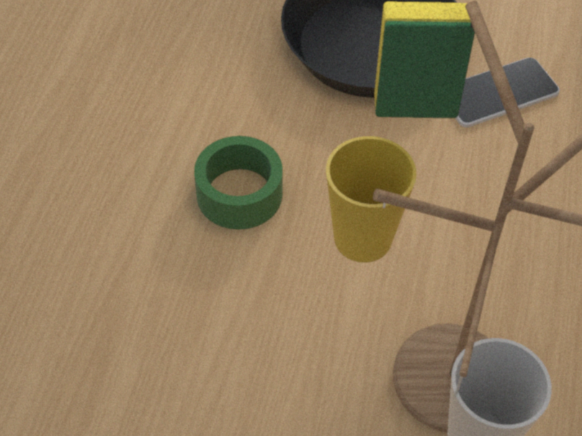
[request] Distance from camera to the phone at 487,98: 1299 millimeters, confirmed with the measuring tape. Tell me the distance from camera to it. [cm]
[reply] 129.9 centimeters
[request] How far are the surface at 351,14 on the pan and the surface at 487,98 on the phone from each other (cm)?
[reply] 23 centimeters
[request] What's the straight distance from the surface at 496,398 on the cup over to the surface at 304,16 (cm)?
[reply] 68.6 centimeters
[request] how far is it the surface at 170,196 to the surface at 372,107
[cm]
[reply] 28.8 centimeters
